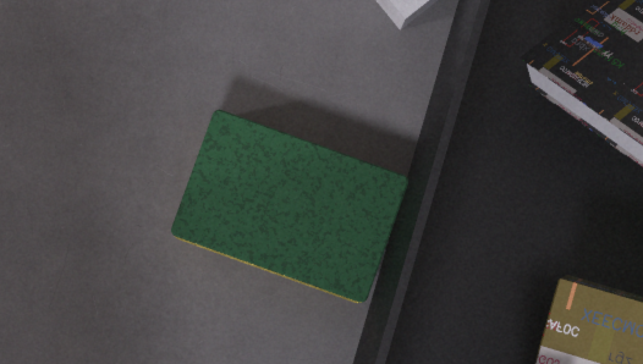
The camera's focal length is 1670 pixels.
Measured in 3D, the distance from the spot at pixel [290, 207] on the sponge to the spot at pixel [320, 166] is 1 inch.
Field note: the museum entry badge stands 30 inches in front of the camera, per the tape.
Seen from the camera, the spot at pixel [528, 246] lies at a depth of 37 inches.
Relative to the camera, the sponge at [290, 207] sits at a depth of 35 inches.
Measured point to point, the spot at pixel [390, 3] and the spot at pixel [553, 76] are 4 inches apart.
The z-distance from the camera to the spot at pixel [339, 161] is 36 inches.
